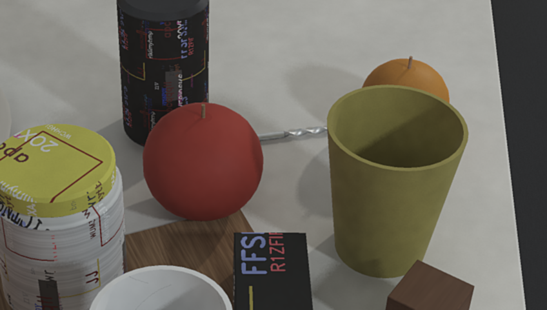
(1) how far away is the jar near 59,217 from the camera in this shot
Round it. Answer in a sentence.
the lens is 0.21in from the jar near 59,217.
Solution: It looks closer to 24in, so I'd double-check that 0.21in.
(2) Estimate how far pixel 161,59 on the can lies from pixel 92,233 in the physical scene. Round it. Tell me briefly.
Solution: About 7in.
